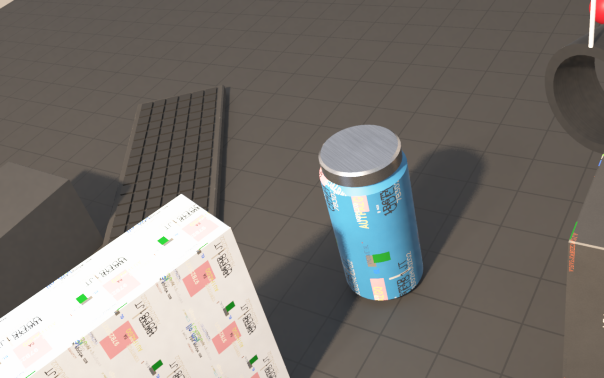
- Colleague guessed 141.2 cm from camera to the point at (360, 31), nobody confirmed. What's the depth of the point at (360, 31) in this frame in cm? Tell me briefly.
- It's roughly 101.8 cm from the lens.
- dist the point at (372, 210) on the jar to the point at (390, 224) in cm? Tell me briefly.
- I get 2.3 cm.
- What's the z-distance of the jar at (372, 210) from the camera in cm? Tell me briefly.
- Maybe 53.2 cm.
